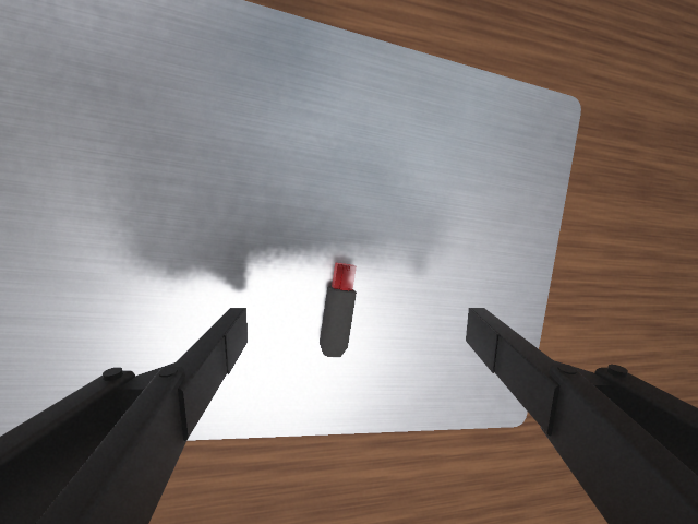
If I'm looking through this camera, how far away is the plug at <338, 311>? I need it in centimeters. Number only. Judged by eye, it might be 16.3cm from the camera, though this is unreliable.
19.3

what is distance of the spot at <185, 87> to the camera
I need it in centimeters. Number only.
17.2

